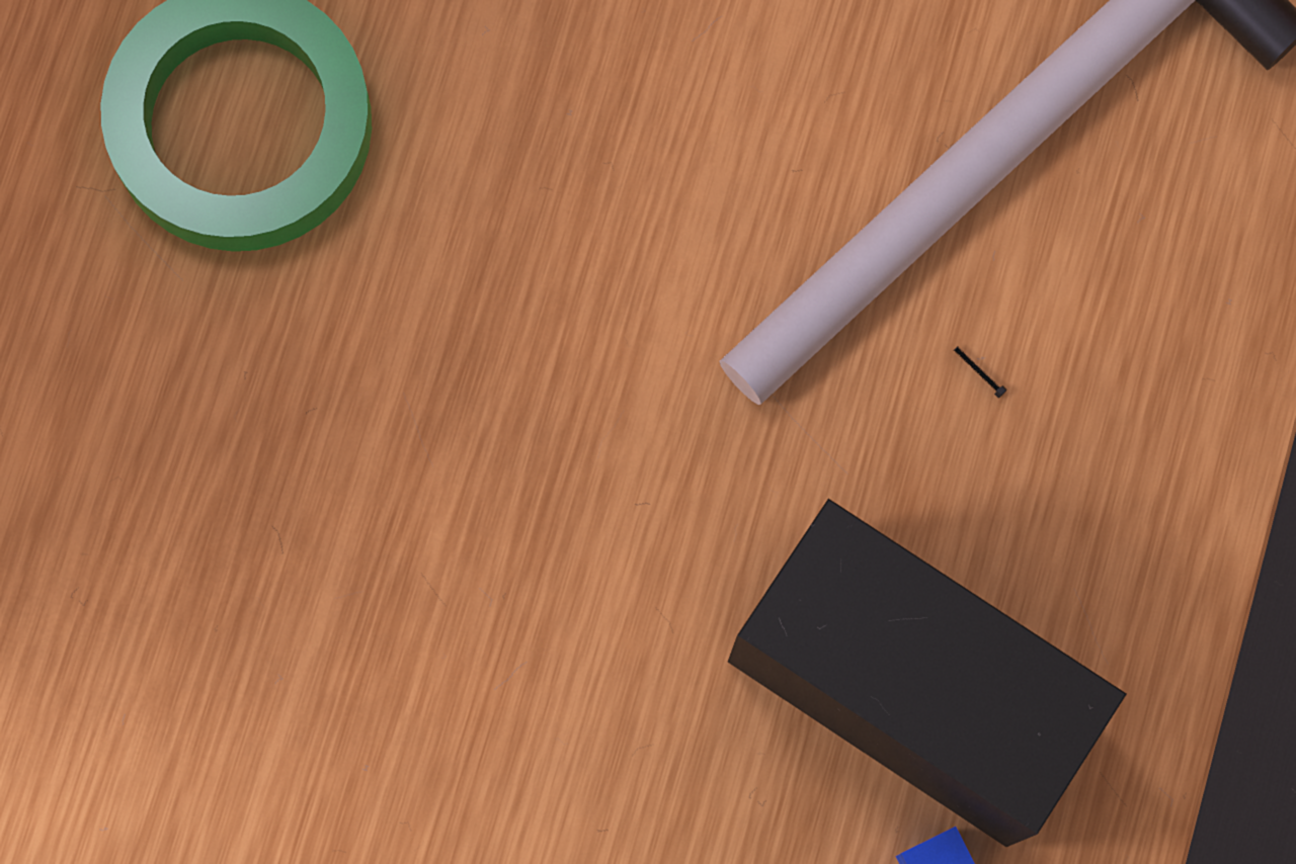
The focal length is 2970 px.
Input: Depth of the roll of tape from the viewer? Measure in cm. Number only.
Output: 123.2
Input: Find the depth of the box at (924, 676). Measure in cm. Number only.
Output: 113.3
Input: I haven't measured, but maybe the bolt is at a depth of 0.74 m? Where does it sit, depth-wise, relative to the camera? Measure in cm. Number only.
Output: 124.4
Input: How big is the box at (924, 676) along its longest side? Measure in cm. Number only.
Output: 13.5
